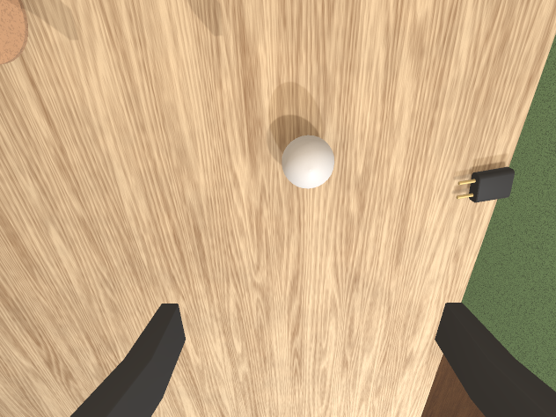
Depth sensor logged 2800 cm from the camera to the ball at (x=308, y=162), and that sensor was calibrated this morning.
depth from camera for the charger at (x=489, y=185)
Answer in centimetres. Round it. around 32 cm
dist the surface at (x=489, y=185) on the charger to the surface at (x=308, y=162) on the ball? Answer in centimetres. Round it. around 23 cm
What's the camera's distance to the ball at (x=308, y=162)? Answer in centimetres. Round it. That 2800 cm doesn't fit this picture. I'd estimate 27 cm.
